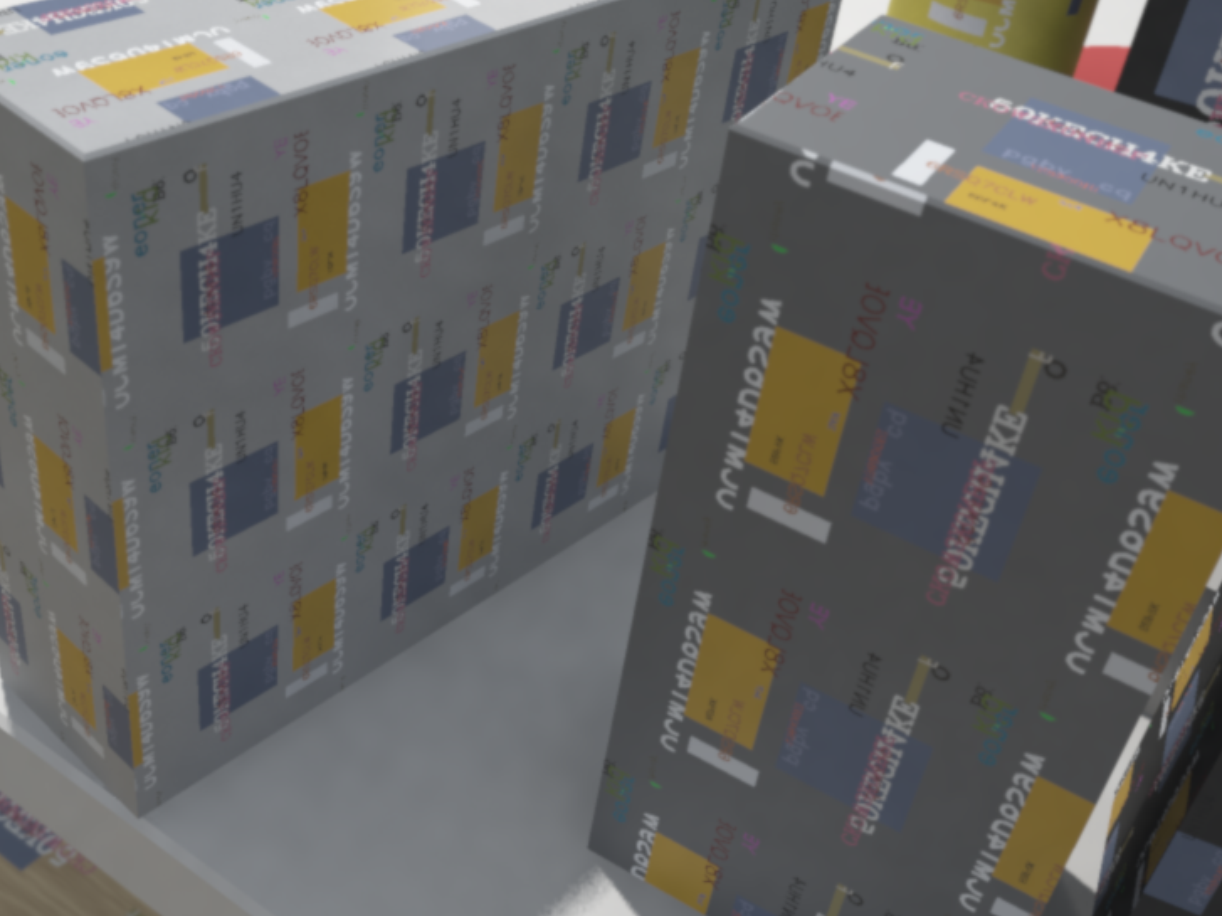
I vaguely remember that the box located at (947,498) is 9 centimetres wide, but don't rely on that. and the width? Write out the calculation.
Depth ≈ 25.3 cm
Opposite edges: (681, 376), (1184, 628)
Apparent size = √((1184 - 681)² + (628 - 376)²) = 563 px
Focal length ≈ 1540 px
True size = depth × apparent size / focal length = 25.3 × 563 / 1540 = 9.2 cm
